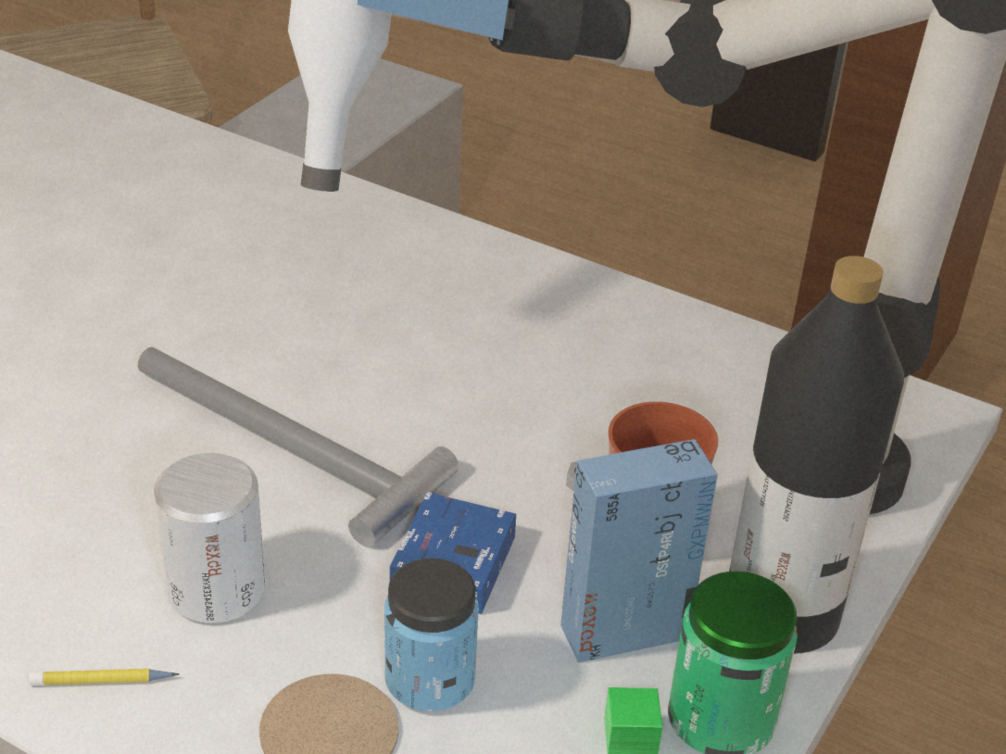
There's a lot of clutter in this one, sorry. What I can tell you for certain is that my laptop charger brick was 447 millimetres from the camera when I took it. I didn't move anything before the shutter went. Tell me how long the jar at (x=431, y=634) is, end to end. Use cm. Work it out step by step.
Depth ≈ 108.7 cm
Edges: (431, 559), (431, 710)
Size in pixels = 710 − 559 = 151 px
Focal length ≈ 1570 px
Physical size = depth × size in pixels / focal length = 108.7 × 151 / 1570 = 10.5 cm
